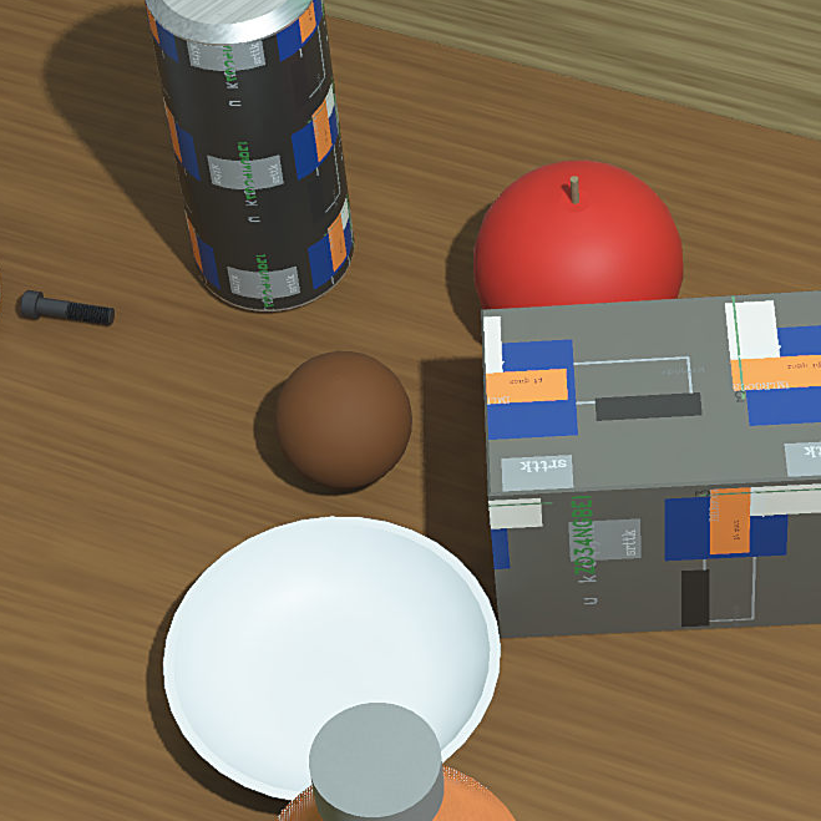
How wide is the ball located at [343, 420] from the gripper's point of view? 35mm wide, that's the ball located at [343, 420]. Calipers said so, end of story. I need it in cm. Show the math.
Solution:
True span ≈ 3.5 cm, as given
There's nothing to calculate: the width is 3.5 cm.
